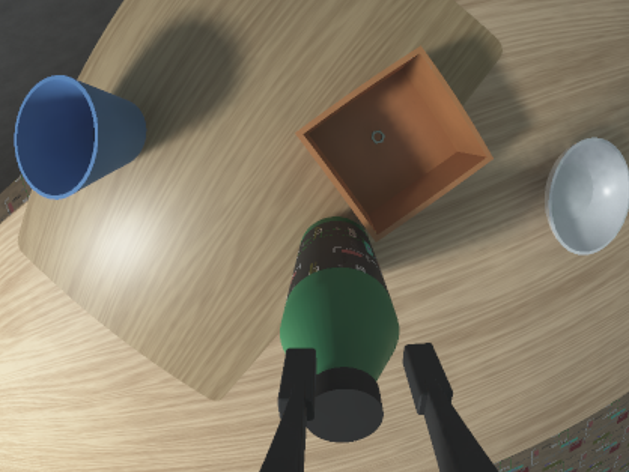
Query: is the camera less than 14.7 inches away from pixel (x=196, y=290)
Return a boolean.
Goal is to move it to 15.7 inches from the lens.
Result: true
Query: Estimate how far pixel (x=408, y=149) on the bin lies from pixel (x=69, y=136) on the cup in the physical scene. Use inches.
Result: 11.3 inches
